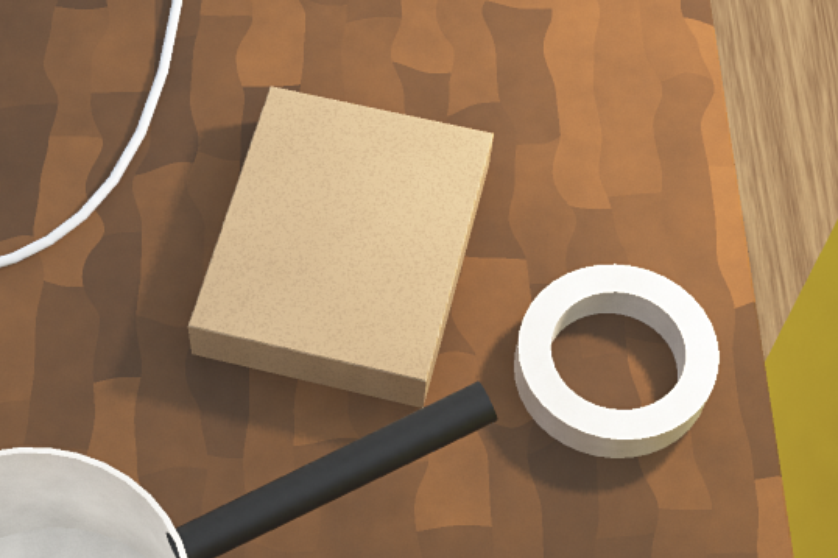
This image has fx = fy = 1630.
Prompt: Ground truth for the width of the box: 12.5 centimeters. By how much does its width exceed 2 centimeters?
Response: 10.5 centimeters.

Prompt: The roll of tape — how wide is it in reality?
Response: Around 10 centimeters.

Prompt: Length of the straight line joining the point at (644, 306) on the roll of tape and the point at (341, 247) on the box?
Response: Around 16 centimeters.

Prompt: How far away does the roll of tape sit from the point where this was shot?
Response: Around 84.8 centimeters.

